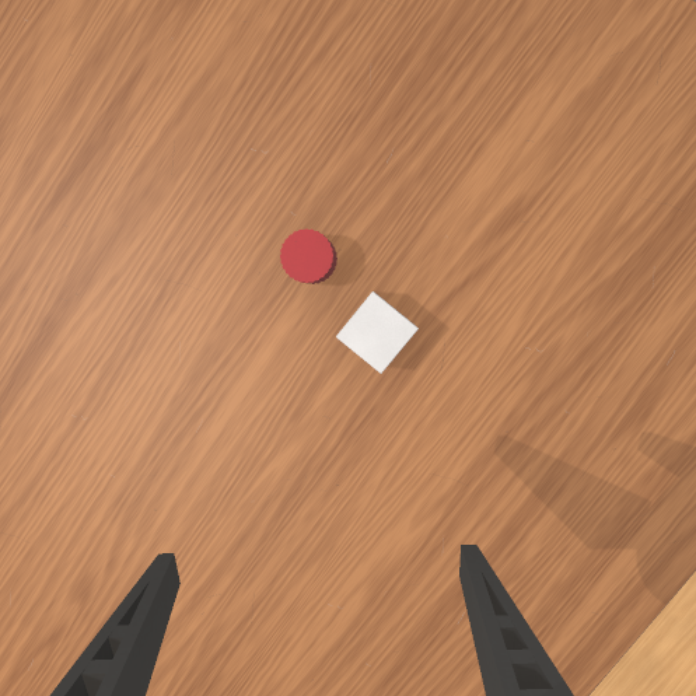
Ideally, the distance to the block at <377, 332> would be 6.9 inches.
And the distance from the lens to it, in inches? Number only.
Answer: 9.8
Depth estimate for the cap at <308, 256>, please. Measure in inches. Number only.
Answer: 9.9
